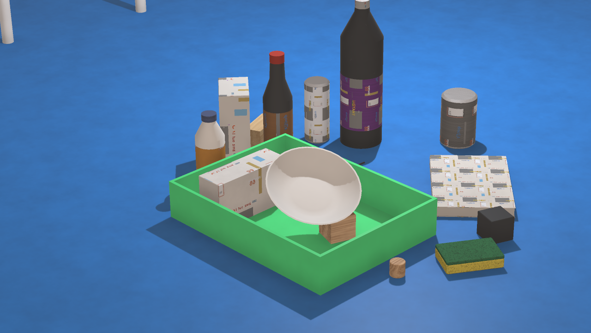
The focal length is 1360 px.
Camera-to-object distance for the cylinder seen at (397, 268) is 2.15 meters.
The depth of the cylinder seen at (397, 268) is 2.15 meters.
